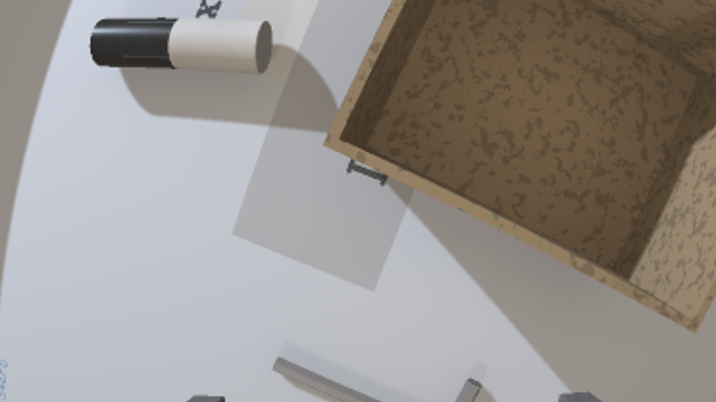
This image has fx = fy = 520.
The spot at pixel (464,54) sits 6.6 inches from the camera.
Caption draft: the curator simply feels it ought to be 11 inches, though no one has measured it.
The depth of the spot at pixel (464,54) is 6.6 inches.
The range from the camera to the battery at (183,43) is 6.4 inches.
